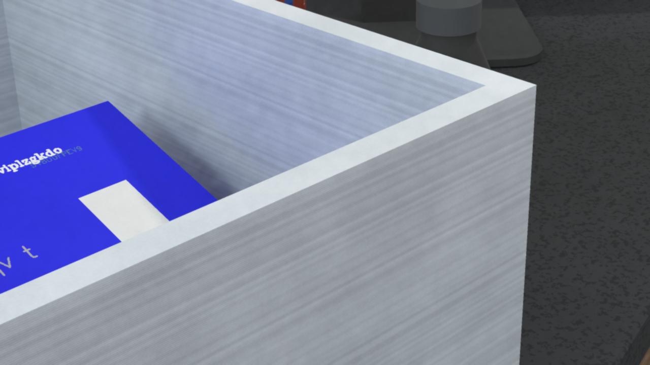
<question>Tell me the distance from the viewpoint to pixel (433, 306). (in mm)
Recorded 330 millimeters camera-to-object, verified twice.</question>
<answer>330 millimeters</answer>
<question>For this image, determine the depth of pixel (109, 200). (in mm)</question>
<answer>401 millimeters</answer>
